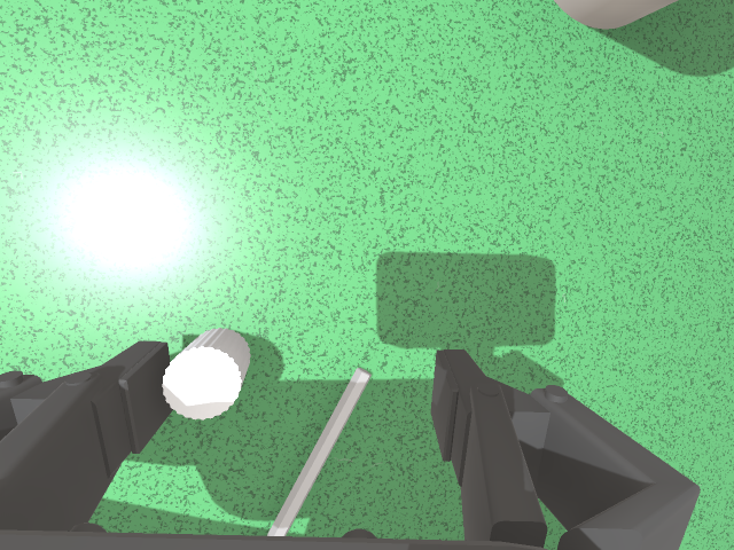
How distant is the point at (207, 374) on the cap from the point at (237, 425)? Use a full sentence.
Measured in 3D, the distance from the point at (207, 374) on the cap to the point at (237, 425) is 1.5 inches.

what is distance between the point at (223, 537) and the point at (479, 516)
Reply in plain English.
Straight-line distance, the point at (223, 537) to the point at (479, 516): 1.6 inches.

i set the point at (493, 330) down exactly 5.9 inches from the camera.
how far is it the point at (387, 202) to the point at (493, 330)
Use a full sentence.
The Euclidean distance from the point at (387, 202) to the point at (493, 330) measures 2.6 inches.

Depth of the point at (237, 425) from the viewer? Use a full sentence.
Relative to the camera, the point at (237, 425) sits at a depth of 5.2 inches.

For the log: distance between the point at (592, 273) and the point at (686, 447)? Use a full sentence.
Going straight from the point at (592, 273) to the point at (686, 447) covers 3.8 inches.

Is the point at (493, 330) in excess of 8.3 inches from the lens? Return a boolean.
false

